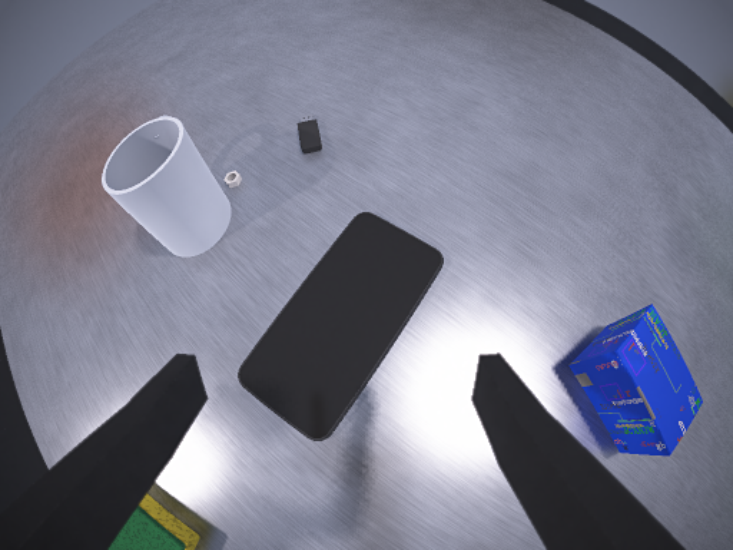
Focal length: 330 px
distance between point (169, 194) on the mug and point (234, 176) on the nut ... 3.8 inches
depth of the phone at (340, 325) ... 8 inches
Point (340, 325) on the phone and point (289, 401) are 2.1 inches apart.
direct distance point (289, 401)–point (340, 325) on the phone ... 2.1 inches
